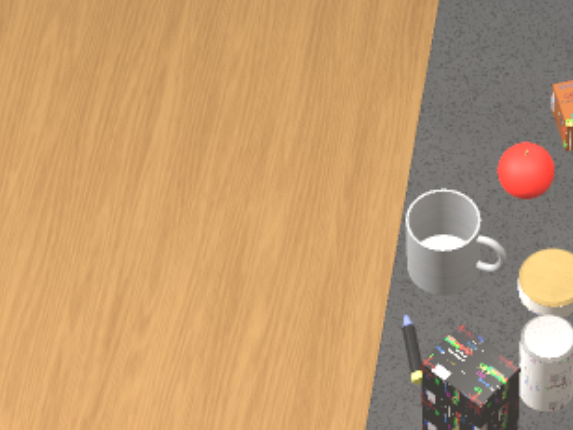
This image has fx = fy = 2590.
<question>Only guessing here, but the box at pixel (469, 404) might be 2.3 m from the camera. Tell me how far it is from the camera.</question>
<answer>around 2.89 m</answer>
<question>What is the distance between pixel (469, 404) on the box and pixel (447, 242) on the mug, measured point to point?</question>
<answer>around 0.37 m</answer>
